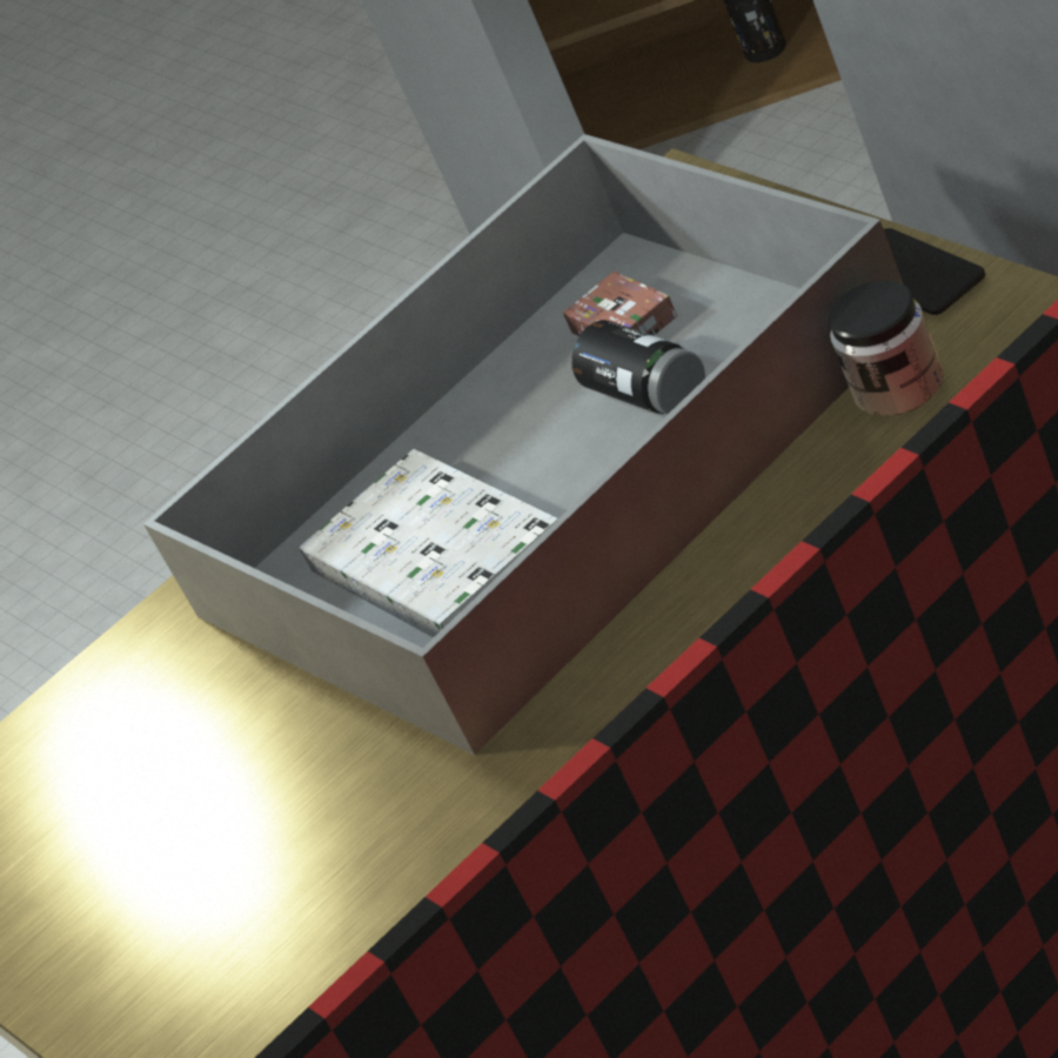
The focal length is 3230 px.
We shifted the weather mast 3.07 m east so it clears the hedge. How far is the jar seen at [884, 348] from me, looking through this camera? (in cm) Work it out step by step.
Actual size ≈ 8.3 cm
Edge pixels: (841, 364), (929, 332)
Size in pixels = √((929 - 841)² + (364 - 332)²) = 94 px
Depth = focal length × actual size / size in pixels = 3230 × 8.3 / 94 = 285.2 cm
